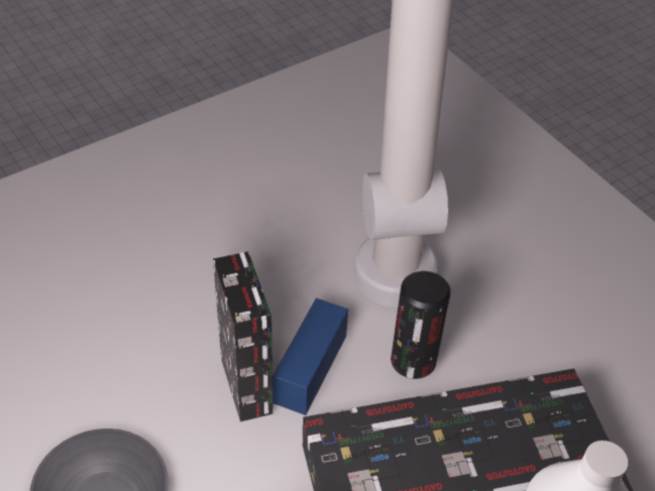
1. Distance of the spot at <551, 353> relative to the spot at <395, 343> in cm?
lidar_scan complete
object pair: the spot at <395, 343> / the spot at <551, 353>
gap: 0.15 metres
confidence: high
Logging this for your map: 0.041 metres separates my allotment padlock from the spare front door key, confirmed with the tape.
15 centimetres
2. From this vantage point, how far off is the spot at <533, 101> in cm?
212.3 centimetres
